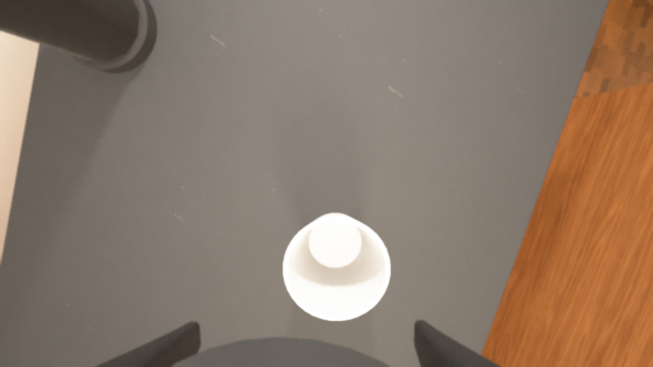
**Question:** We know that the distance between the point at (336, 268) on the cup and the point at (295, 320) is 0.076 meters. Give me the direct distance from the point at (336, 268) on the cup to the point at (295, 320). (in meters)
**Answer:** 0.076

